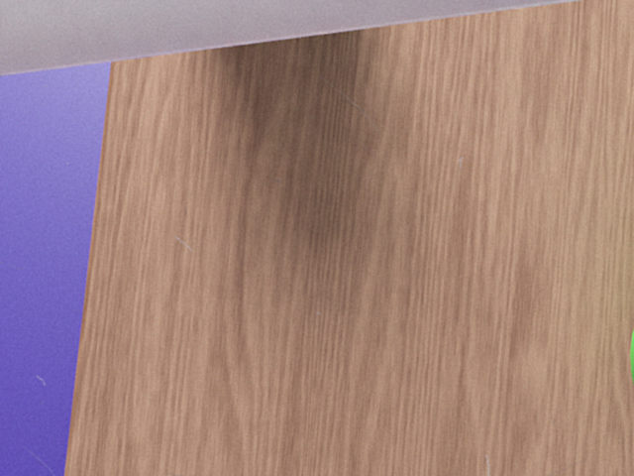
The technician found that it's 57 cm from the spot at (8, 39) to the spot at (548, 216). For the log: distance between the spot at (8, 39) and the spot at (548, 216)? 57 cm.
